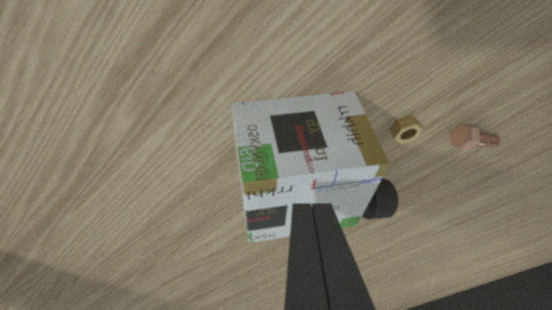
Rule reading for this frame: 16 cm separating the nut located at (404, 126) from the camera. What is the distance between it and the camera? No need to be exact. 16 cm
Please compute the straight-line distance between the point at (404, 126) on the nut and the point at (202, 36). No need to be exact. 11 cm
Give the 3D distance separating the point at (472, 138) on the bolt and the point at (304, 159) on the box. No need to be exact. 11 cm
